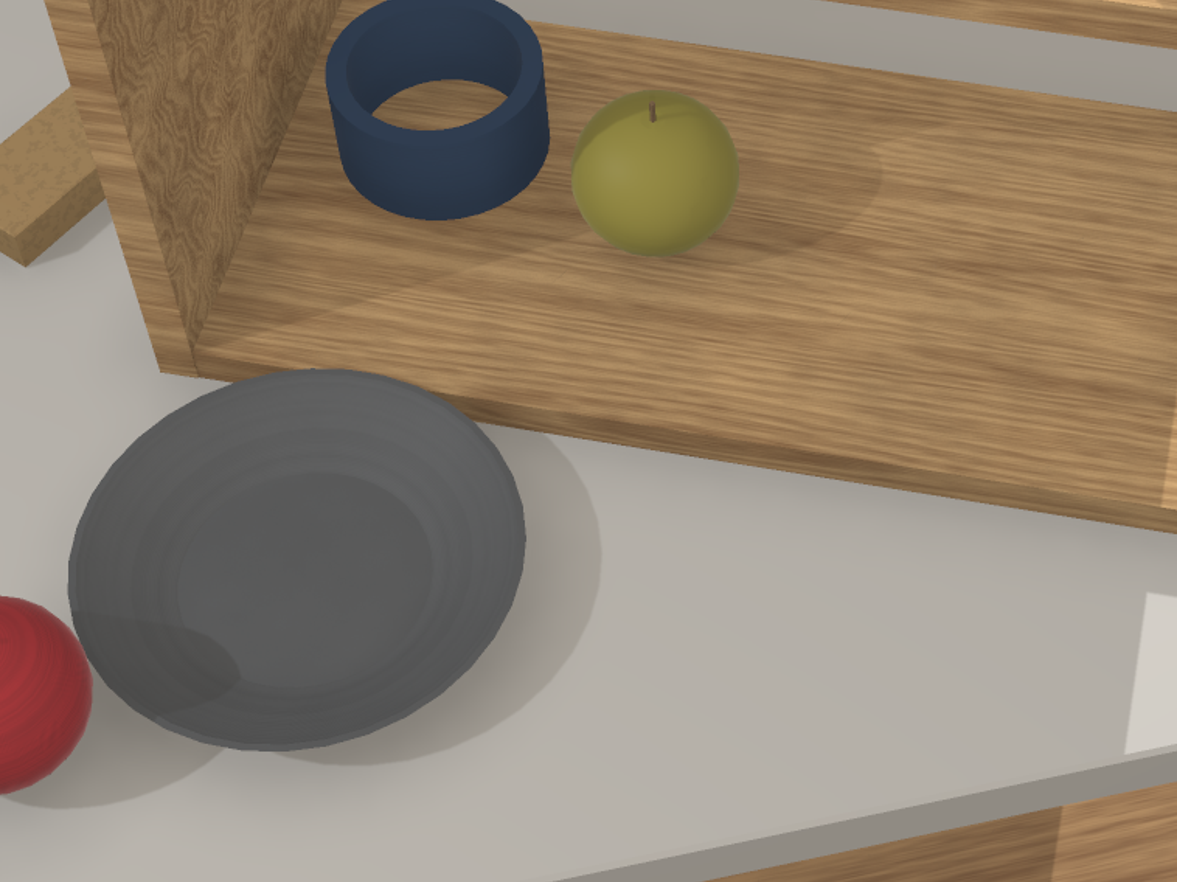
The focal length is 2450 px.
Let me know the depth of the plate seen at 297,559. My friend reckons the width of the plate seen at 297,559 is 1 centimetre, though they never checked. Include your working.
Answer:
Real size ≈ 17.6 cm
Endpoints: (72, 623), (519, 496)
Size in pixels = √((519 - 72)² + (623 - 496)²) = 465 px
Depth = focal length · real size / size in pixels = 2450 · 17.6 / 465 = 92.7 cm
